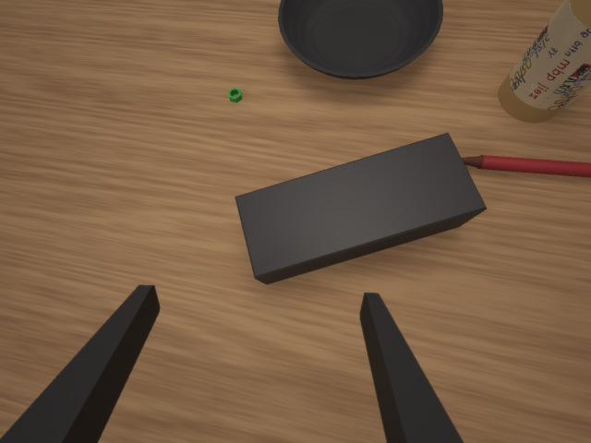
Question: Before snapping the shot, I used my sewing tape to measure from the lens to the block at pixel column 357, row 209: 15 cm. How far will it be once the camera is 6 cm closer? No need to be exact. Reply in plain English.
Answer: It works out to 9 cm.

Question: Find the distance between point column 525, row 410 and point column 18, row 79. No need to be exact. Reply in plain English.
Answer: I get 39 cm.

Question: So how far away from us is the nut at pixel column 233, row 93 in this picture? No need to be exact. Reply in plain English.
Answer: The depth is 22 cm.

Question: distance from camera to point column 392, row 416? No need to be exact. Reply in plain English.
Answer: 8 cm.

